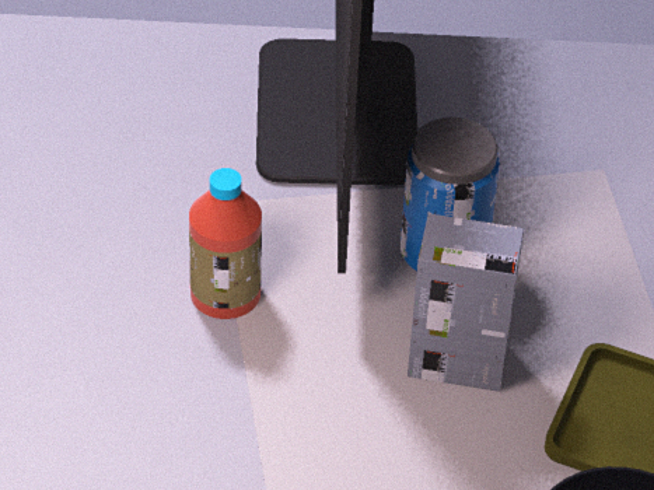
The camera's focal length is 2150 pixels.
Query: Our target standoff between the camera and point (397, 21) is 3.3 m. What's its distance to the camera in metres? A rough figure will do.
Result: 3.5 m
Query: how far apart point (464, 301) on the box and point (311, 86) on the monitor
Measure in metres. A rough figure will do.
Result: 0.4 m
